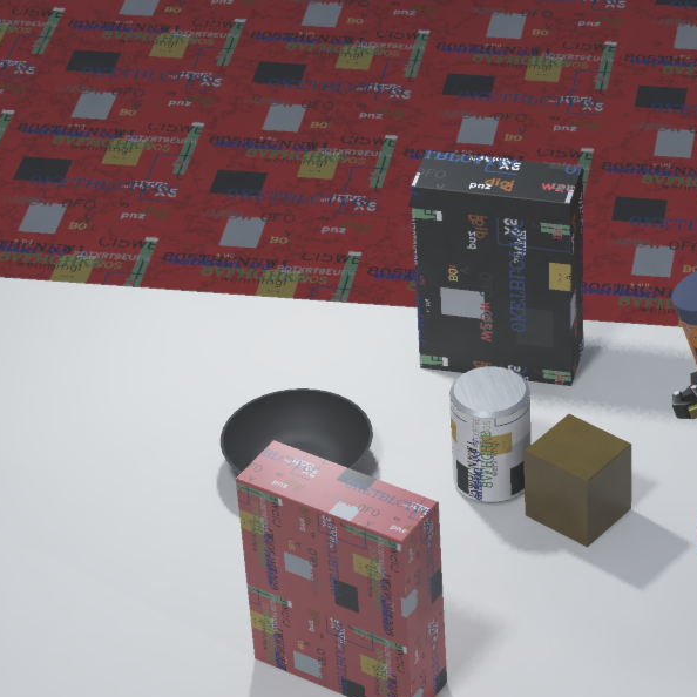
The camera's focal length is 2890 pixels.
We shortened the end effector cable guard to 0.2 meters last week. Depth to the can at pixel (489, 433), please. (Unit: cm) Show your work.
Physical span ≈ 12.6 cm
Edges: (489, 366), (492, 501)
Span in the image = sqrt((492 - 489)^2 + (501 - 366)^2) = 135 px
Distance = focal length * physical span / span in the image = 2890 * 12.6 / 135 = 269.7 cm
